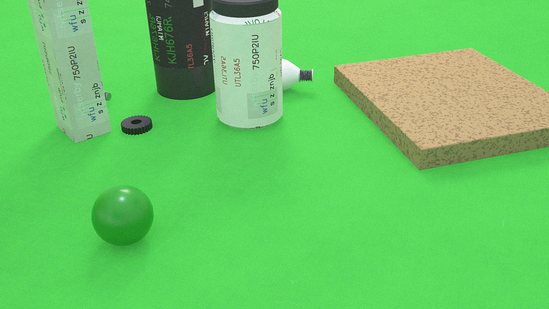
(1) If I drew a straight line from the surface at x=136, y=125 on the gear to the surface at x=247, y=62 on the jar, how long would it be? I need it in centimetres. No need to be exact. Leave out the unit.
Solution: 14
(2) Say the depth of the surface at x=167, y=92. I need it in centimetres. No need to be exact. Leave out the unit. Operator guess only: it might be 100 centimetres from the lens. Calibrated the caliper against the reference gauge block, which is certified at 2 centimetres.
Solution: 68
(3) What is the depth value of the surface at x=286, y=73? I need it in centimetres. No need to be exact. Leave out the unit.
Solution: 67
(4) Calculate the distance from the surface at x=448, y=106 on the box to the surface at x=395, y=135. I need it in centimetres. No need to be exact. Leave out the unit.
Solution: 8
